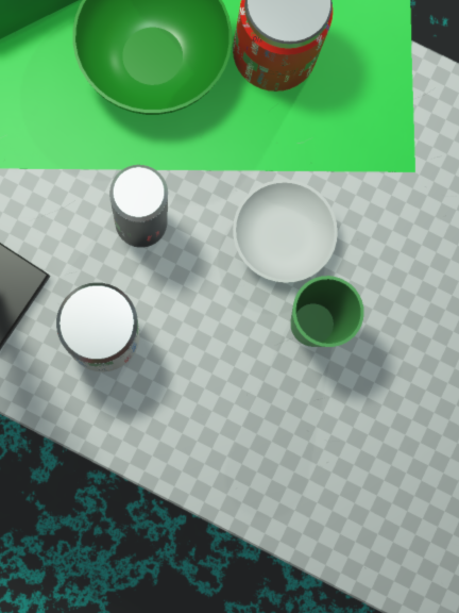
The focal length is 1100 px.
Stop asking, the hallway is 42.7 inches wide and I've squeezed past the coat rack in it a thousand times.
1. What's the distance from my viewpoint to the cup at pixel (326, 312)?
approximately 43.8 inches
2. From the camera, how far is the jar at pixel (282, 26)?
approximately 39.9 inches
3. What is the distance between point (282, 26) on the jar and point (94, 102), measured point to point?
approximately 8.9 inches
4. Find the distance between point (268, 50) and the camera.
approximately 40.5 inches
